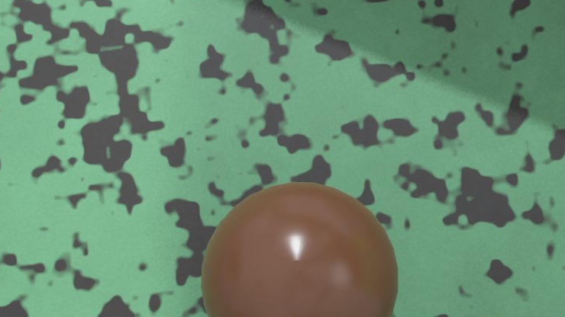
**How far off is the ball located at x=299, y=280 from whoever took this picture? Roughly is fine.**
30 cm.

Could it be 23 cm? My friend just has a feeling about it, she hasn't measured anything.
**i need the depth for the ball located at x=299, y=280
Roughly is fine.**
30 cm.

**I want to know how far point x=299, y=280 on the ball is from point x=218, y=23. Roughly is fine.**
8 cm.

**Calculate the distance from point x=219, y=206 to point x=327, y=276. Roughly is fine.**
5 cm.

